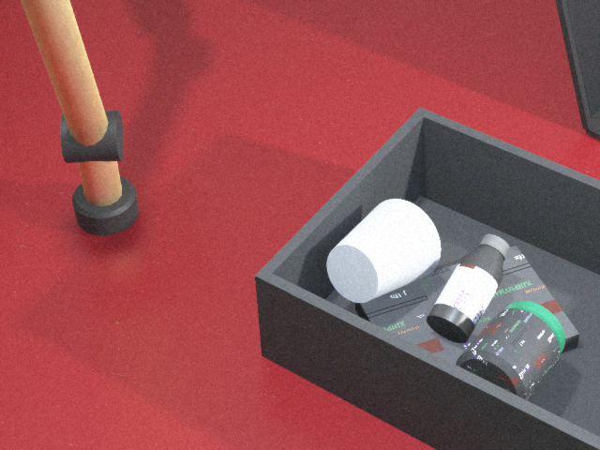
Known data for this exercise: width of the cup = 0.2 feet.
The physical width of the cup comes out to 0.2 feet.
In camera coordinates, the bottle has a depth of 3.2 feet.
